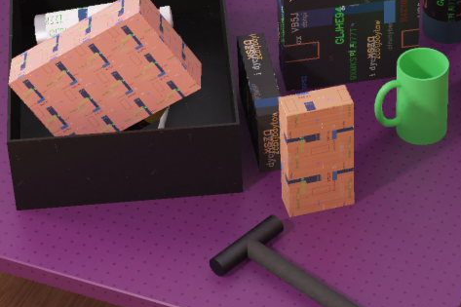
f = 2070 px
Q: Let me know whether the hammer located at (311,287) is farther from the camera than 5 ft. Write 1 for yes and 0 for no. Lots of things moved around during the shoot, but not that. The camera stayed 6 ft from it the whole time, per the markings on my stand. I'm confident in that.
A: 1.
